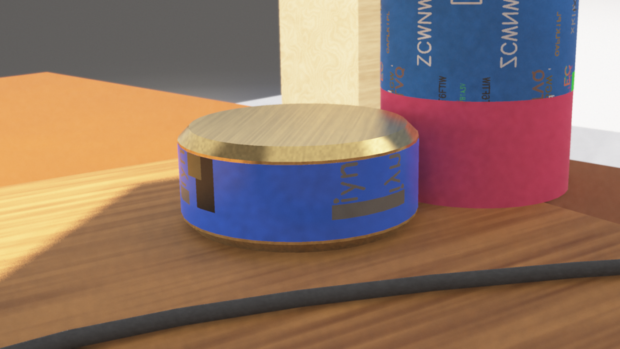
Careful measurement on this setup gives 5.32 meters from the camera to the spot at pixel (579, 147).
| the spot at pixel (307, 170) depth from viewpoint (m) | 0.31 |
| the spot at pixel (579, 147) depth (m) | 5.32 |
